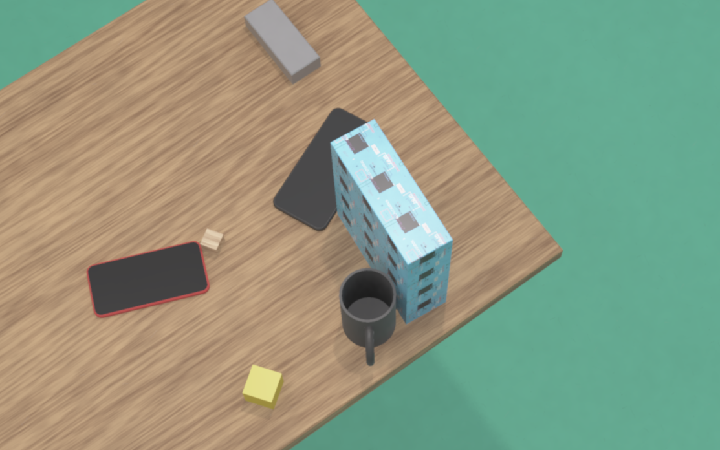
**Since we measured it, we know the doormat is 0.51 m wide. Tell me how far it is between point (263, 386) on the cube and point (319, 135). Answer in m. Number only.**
0.34

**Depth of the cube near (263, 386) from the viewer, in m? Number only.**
1.65

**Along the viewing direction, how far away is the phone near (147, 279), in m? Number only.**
1.73

